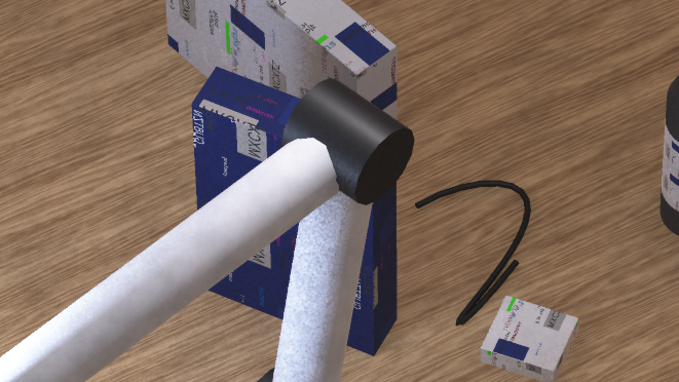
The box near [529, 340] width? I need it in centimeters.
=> 8
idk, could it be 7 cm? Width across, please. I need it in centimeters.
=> 8
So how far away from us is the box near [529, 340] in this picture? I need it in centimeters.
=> 536
